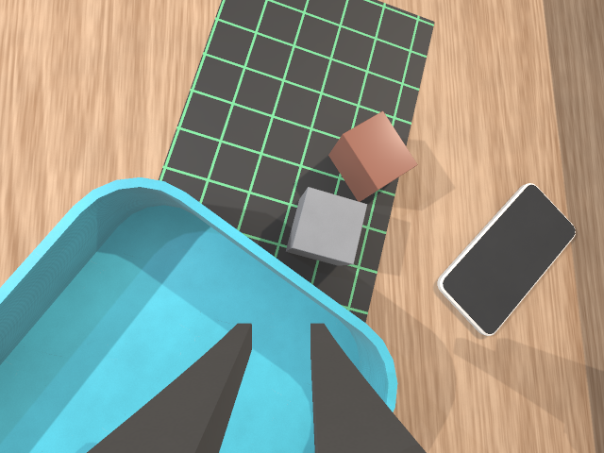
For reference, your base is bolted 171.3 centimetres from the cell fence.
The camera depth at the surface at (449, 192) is 35.8 centimetres.
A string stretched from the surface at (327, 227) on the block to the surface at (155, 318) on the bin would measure 16.8 centimetres.
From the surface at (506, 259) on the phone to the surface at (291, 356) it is 23.6 centimetres.
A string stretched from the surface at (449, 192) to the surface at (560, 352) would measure 19.9 centimetres.
